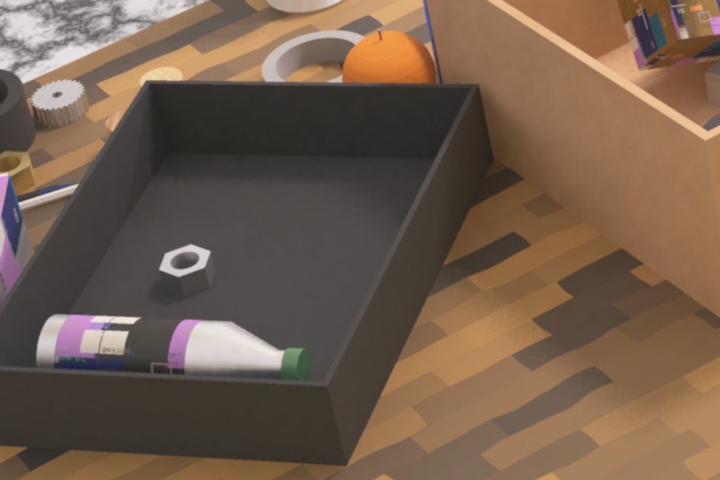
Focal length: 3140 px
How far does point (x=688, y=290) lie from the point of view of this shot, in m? 2.41
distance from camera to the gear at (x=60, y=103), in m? 2.79
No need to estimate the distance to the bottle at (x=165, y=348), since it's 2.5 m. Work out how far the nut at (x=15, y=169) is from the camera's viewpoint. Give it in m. 2.85
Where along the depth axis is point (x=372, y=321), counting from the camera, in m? 2.49
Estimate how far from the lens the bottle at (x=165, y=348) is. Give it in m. 2.5
